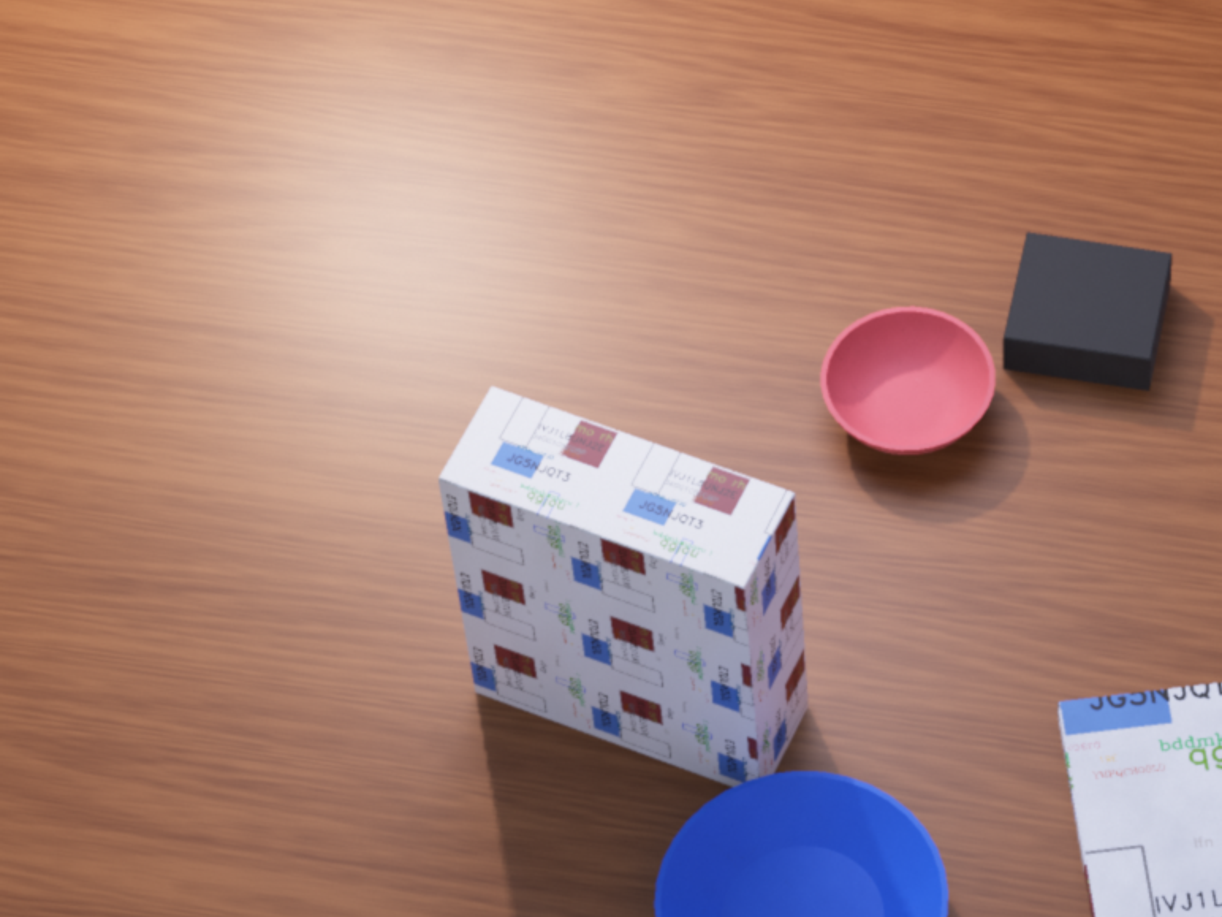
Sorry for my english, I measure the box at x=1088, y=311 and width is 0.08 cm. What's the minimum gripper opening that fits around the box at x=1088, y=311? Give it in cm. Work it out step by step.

0.08 cm can't be right, so I'll go by the picture.
Depth ~ 257.9 cm
Edges: (1012, 300), (1162, 322)
Span in the image = sqrt((1162 - 1012)**2 + (322 - 300)**2) = 152 px
Focal length ~ 4800 px
True span = depth * span in the image / focal length = 257.9 * 152 / 4800 = 8.2 cm
